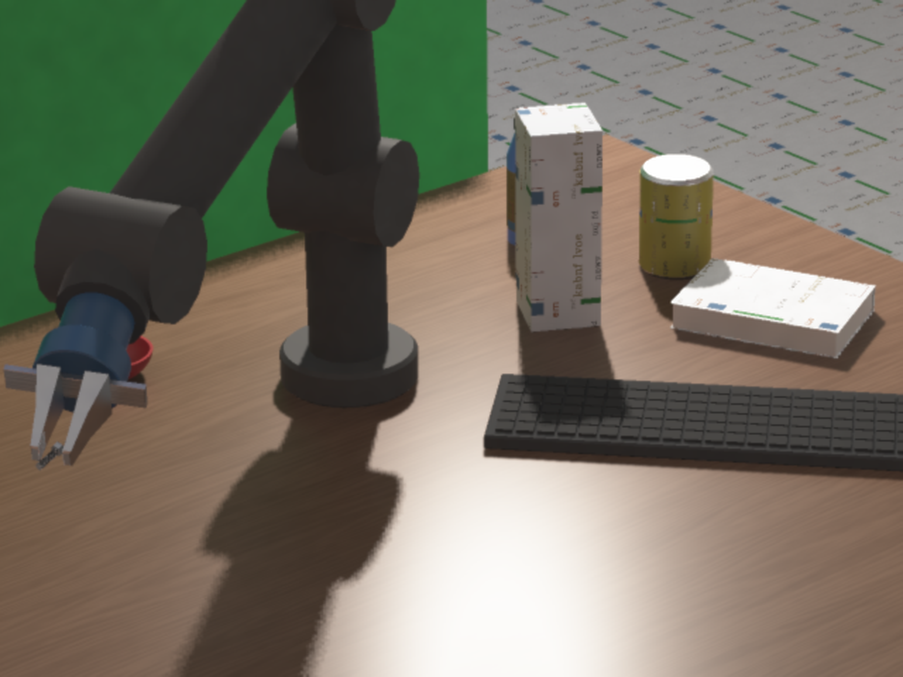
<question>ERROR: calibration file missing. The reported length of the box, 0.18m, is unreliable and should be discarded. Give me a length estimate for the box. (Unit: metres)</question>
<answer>0.22</answer>
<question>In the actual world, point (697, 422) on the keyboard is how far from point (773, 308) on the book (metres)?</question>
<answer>0.24</answer>
